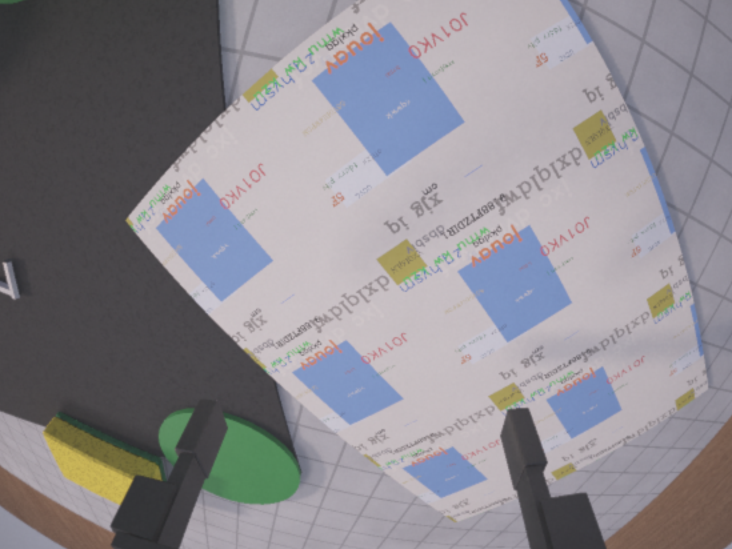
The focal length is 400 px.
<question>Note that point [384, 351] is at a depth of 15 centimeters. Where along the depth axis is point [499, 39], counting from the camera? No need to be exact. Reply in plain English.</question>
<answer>The range from the camera to point [499, 39] is 10 centimeters.</answer>
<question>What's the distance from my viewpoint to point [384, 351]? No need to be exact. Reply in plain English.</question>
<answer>Point [384, 351] has a depth from the camera of 15 centimeters.</answer>
